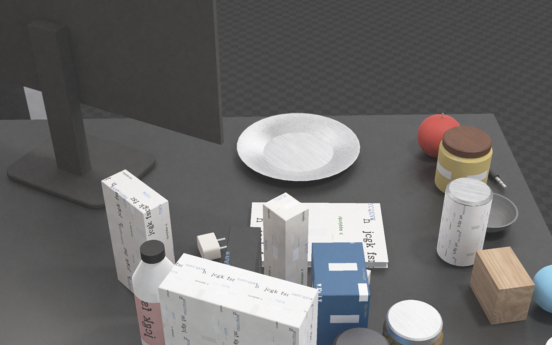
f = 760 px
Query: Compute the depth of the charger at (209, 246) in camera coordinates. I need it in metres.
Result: 1.137
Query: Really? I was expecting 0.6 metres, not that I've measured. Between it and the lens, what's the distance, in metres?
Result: 1.137
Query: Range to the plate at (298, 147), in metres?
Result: 1.391
